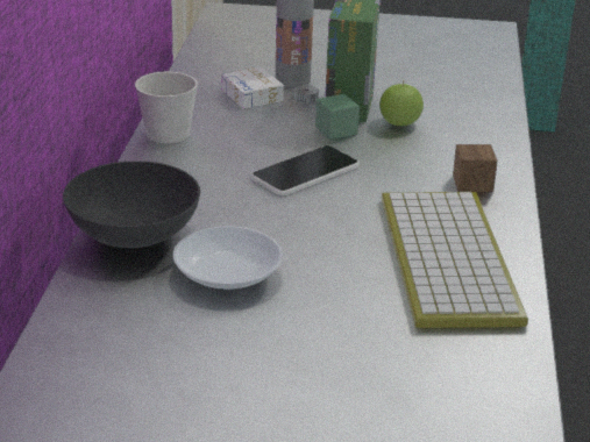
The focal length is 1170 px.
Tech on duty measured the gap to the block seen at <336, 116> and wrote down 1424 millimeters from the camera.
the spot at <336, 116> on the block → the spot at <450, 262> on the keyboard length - 320 millimeters.
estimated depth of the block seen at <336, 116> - 1424 millimeters.
